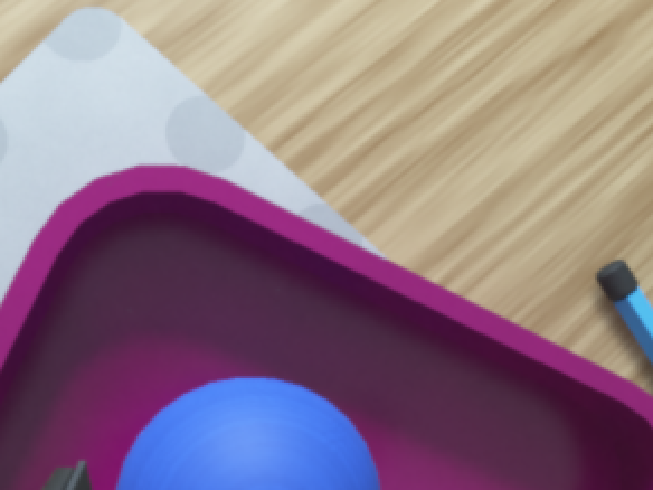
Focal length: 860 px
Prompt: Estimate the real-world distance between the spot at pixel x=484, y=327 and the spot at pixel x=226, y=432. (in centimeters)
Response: Roughly 7 cm in a straight line.

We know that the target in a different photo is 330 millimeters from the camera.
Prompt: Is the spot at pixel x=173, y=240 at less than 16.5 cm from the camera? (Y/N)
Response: N.

